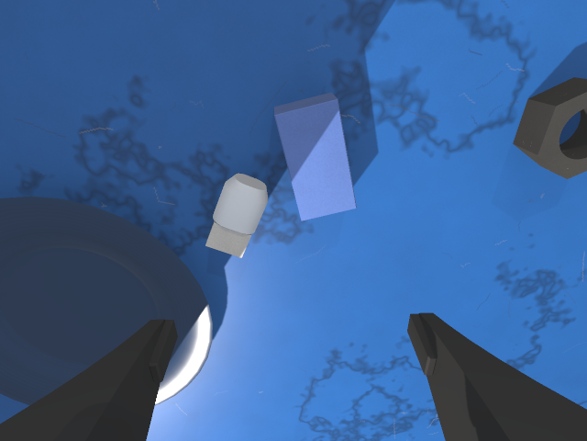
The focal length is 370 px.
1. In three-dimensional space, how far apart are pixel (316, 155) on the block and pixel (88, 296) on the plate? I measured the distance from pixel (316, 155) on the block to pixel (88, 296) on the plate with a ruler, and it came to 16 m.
That 16 m doesn't fit this picture. I'd estimate 15.8 centimetres.
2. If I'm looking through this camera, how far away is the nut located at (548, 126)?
16.5 centimetres
